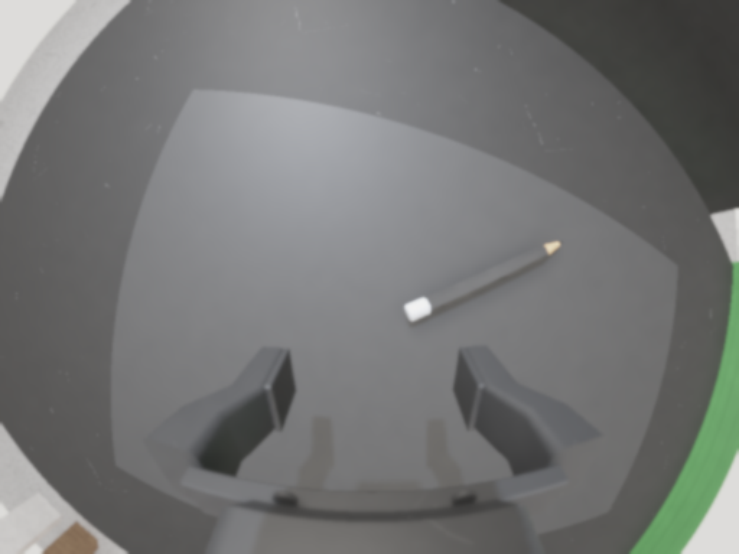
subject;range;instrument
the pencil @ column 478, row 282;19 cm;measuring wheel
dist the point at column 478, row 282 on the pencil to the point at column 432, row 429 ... 11 cm.
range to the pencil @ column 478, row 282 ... 19 cm.
